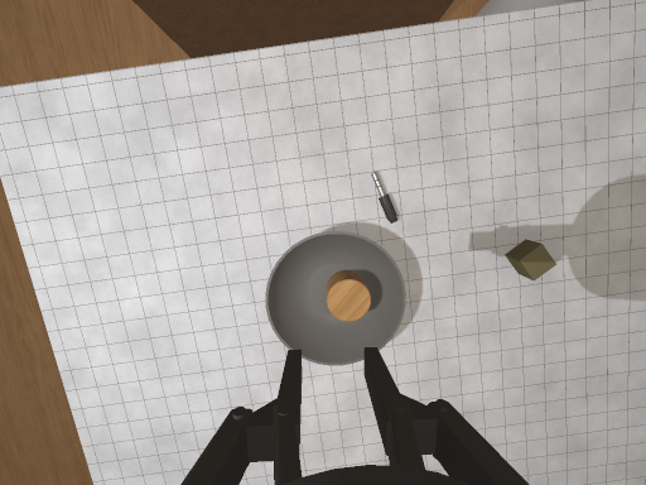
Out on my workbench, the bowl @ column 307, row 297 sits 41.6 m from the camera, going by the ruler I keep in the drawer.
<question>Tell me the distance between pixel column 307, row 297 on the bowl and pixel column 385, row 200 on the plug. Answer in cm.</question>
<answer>around 15.1 cm</answer>
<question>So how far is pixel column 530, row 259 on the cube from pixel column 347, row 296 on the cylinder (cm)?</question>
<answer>around 21.3 cm</answer>
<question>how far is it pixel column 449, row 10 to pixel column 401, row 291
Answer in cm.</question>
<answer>around 129.1 cm</answer>
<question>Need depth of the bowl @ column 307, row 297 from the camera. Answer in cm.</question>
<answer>About 41.6 cm, going by the photo. Is 41.6 m a typo?</answer>
